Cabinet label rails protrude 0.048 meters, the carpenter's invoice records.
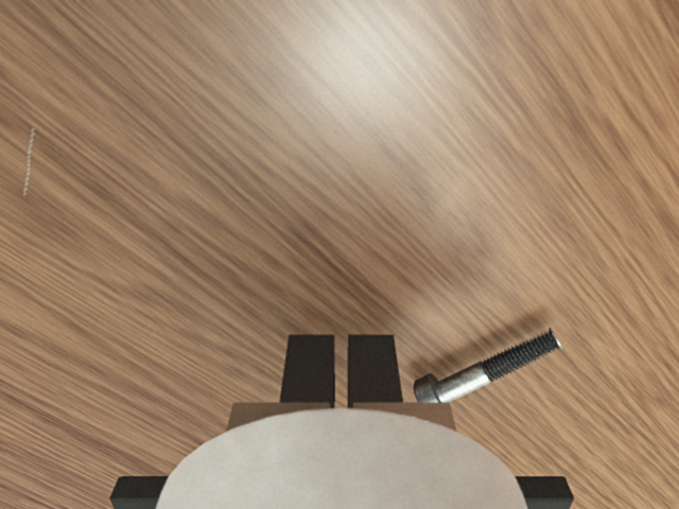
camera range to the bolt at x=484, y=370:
0.154 meters
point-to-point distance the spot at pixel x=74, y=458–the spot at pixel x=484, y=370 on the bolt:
0.168 meters
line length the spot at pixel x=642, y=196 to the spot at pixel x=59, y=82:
0.16 meters
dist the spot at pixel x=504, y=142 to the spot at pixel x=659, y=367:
0.108 meters
